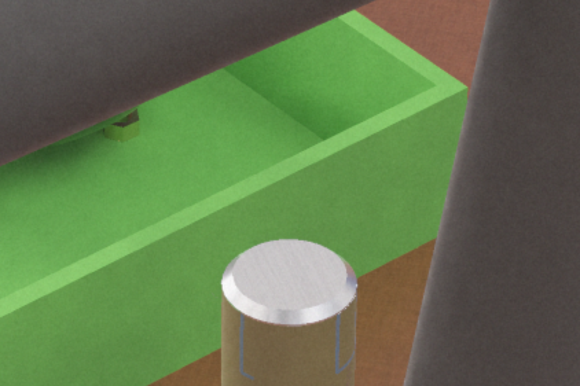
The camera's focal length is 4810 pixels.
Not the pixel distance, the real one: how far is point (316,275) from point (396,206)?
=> 22 centimetres.
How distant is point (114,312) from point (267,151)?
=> 19 centimetres.
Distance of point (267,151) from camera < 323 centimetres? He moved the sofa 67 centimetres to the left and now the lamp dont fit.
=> Yes.
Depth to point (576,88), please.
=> 149 centimetres.
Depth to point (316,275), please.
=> 189 centimetres.
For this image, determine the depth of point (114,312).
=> 201 centimetres.
